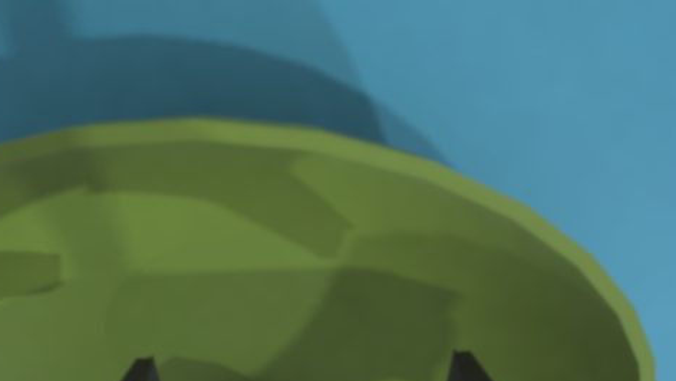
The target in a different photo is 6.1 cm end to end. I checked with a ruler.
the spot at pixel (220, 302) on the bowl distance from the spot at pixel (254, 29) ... 7.8 cm
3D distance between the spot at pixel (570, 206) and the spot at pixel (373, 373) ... 7.9 cm
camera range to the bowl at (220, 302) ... 15.1 cm
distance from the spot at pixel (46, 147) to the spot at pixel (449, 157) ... 9.5 cm
